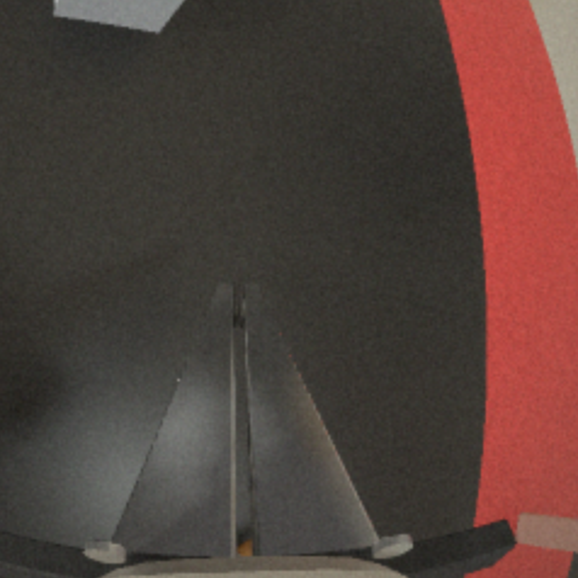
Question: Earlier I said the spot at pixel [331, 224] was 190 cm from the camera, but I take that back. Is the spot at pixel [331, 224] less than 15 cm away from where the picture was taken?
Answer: no

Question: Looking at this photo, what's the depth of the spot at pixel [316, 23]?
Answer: Estimated at 19.3 cm.

